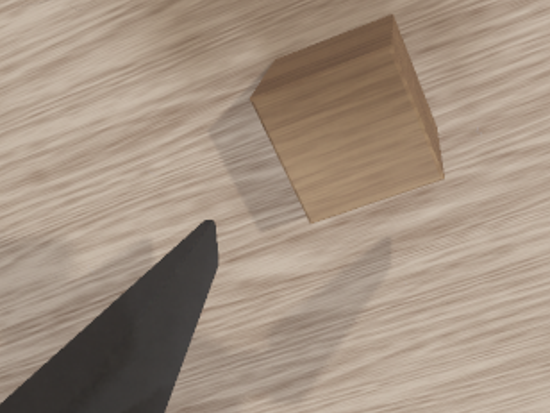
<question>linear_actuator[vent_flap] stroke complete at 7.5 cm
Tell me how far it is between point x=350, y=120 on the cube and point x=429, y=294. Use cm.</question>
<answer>9.6 cm</answer>
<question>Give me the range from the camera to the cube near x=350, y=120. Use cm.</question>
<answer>17.1 cm</answer>
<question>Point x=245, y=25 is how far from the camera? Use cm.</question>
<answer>20.4 cm</answer>
